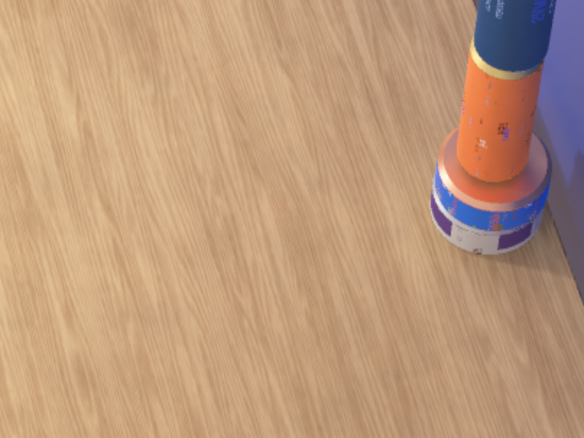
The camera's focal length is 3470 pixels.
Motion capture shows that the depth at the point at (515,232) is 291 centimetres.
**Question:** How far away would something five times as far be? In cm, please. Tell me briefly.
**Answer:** That comes to 1455 centimetres.

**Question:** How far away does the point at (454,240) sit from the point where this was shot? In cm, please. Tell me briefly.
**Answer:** The depth is 293 centimetres.

